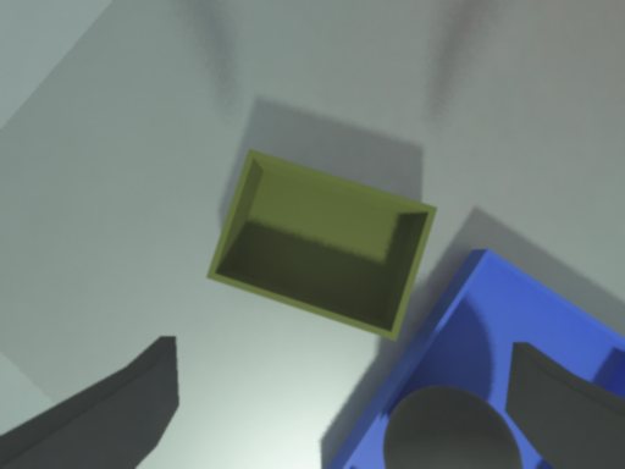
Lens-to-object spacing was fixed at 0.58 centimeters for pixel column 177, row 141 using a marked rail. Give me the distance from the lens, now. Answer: It looks closer to 22.9 centimeters, so I'd double-check that 0.58 centimeters.
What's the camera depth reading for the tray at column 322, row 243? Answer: 21.9 centimeters
